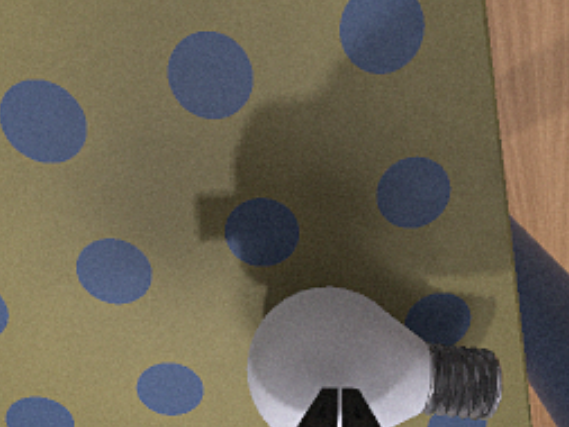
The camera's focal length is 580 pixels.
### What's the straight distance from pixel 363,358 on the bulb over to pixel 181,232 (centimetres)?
7.9 cm.

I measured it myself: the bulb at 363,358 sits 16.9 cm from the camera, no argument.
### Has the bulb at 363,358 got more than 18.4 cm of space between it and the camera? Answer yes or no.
No.

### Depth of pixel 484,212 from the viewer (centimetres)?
20.3 cm.

